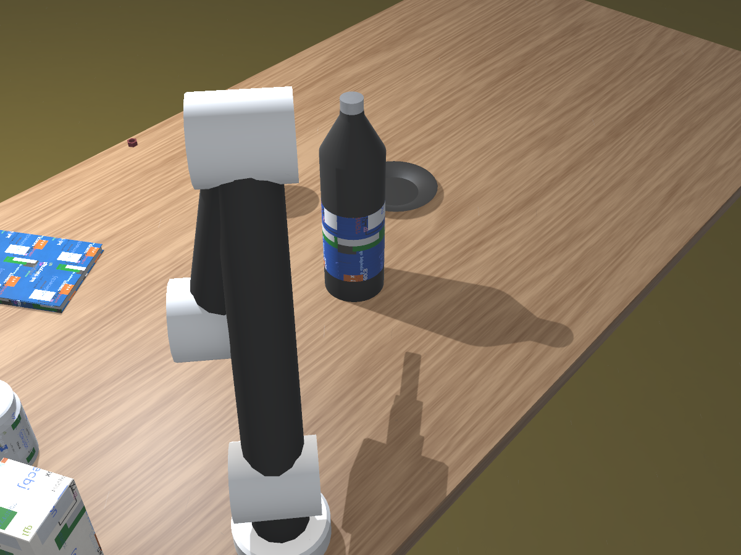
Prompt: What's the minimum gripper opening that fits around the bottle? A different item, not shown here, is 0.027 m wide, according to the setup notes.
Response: 0.085 m

